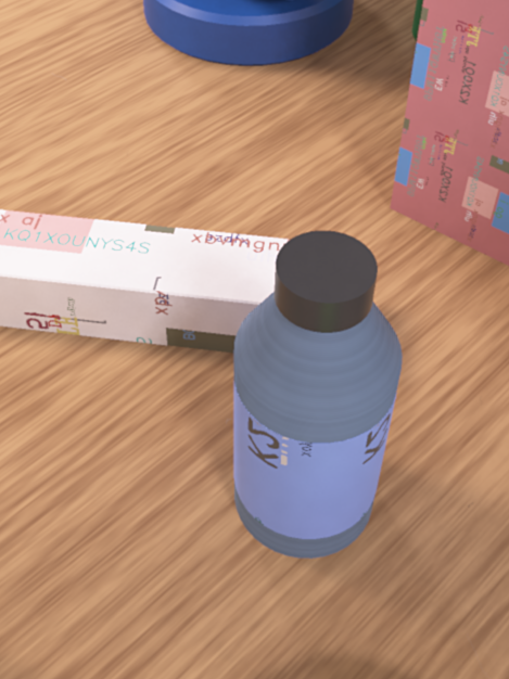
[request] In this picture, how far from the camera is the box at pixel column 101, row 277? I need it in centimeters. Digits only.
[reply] 38.9
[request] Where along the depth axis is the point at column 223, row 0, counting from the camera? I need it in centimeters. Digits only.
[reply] 54.2
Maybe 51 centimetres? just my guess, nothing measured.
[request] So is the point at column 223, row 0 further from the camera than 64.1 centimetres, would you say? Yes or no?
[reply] no
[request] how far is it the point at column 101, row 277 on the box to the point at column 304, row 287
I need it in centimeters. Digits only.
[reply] 15.2
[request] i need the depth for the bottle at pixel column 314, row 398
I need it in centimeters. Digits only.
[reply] 27.6
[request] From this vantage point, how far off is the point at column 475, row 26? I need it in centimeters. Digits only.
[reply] 37.3
